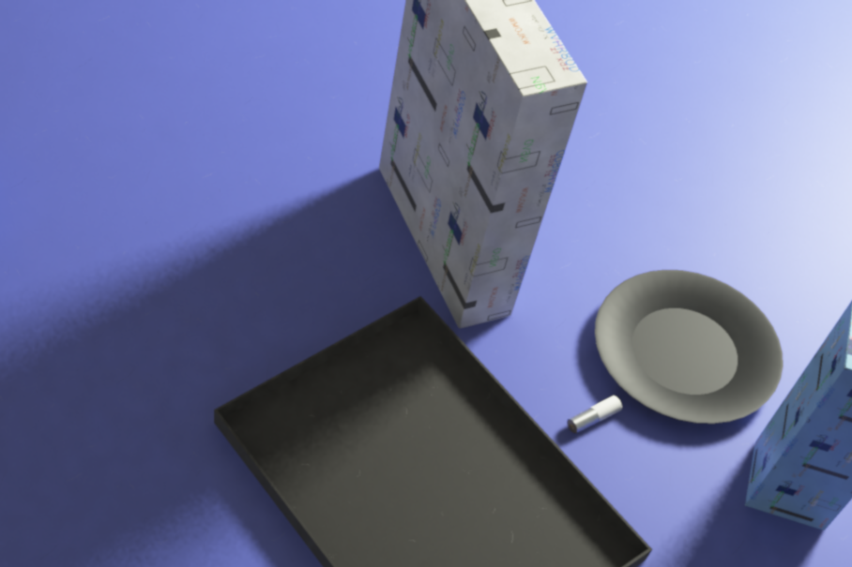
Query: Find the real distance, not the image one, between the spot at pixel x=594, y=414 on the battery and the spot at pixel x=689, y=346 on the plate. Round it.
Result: 13 cm
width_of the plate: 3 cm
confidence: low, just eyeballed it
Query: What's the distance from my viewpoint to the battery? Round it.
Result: 114 cm
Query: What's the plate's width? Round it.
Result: 17 cm
